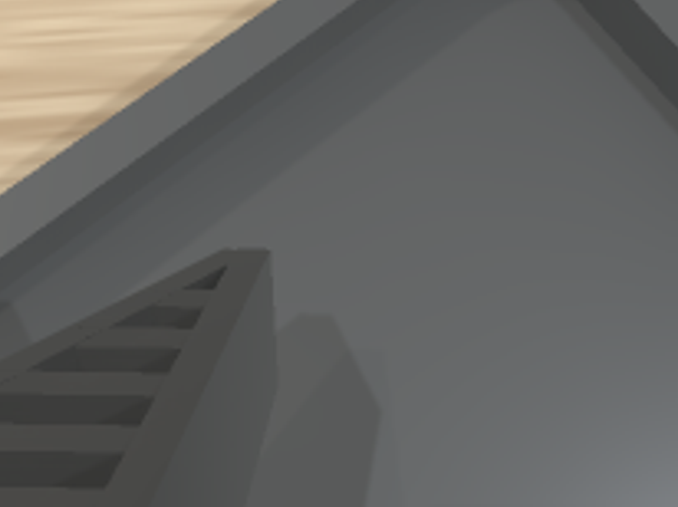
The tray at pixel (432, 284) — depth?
185 millimetres

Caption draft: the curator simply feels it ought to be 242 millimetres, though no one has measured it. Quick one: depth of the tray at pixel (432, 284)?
185 millimetres

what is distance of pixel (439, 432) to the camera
179 millimetres

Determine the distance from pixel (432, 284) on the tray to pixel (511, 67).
39 millimetres

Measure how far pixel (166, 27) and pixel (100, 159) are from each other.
33 millimetres

